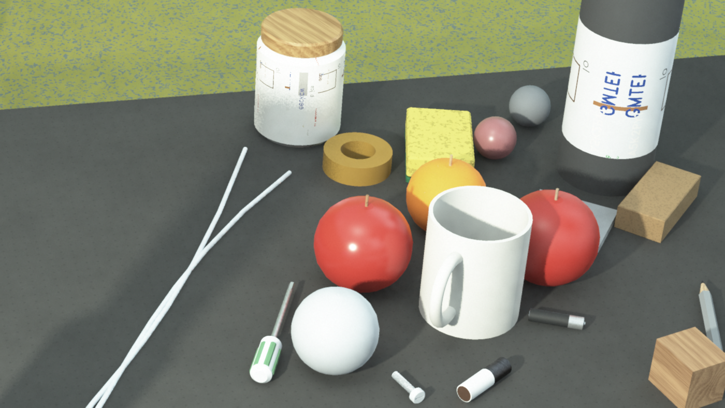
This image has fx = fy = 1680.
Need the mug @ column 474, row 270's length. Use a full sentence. The overall length of the mug @ column 474, row 270 works out to 0.4 ft.
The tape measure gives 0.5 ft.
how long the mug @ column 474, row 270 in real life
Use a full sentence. The span of the mug @ column 474, row 270 along its longest direction is 0.5 ft.
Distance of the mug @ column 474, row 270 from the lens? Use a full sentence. The camera is separated from the mug @ column 474, row 270 by 5.3 ft.
